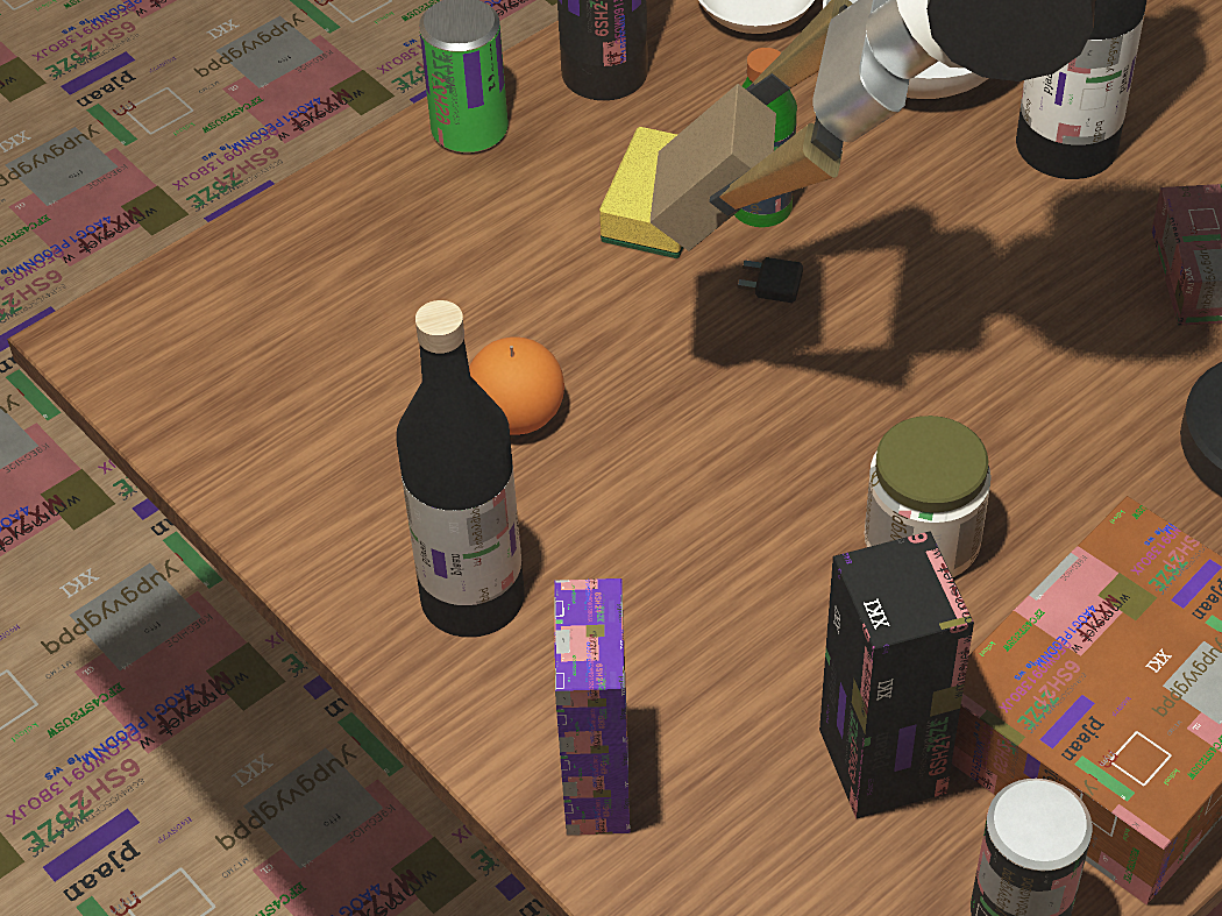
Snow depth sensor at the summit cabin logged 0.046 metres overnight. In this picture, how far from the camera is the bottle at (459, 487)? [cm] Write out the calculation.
Physical size ~ 7.4 cm
Edge pixels: (402, 475), (511, 461)
Size in pixels = sqrt((511 - 402)**2 + (475 - 461)**2) = 110 px
Focal length ~ 2400 px
Distance = focal length * physical size / size in pixels = 2400 * 7.4 / 110 = 161.5 cm
